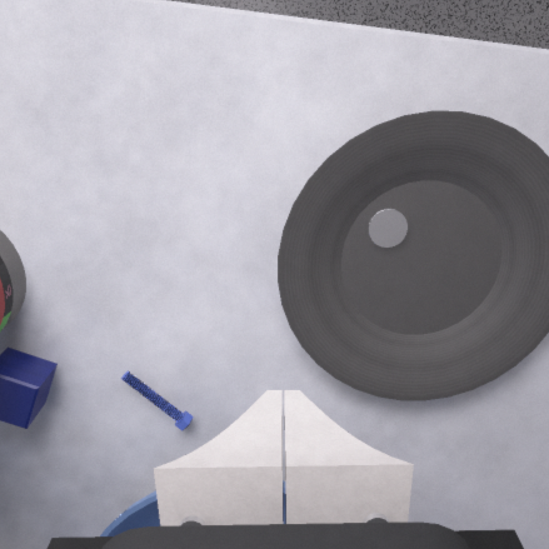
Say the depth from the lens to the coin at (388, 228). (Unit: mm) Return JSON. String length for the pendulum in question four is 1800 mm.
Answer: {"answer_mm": 257}
